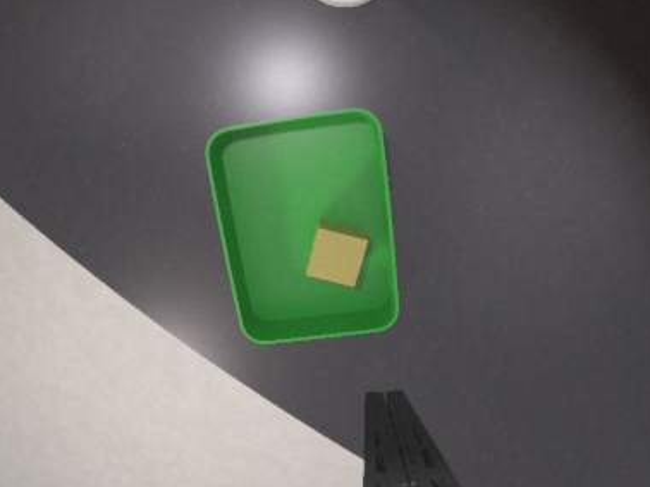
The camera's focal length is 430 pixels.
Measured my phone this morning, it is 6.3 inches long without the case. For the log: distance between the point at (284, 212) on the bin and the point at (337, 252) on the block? Approx. 3.2 inches
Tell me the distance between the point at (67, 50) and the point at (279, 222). Approx. 13.3 inches
